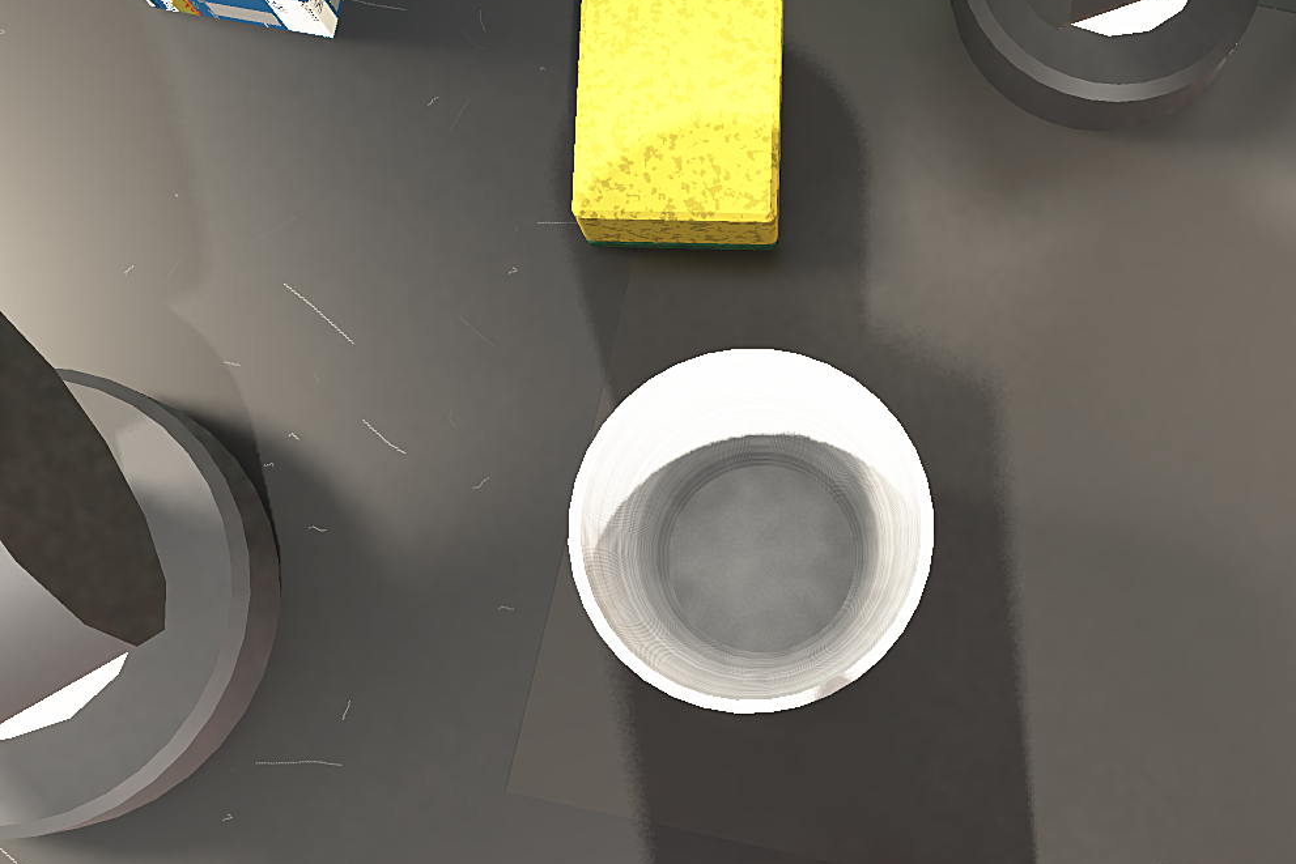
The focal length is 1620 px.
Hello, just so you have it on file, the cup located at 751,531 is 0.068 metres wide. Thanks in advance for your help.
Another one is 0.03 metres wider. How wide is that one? 0.098 metres
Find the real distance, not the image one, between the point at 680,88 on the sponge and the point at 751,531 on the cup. 0.104 metres
